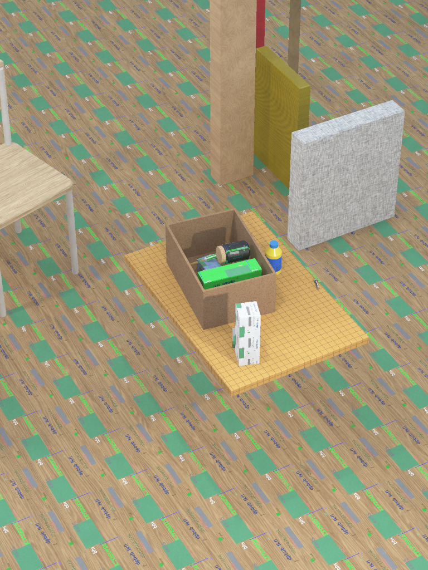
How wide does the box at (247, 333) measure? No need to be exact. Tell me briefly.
Looks like 8 centimetres.
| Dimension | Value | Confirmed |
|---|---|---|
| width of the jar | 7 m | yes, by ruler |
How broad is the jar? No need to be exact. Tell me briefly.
I think there's been a mix-up: it looks like 7 centimetres, not 7 m.
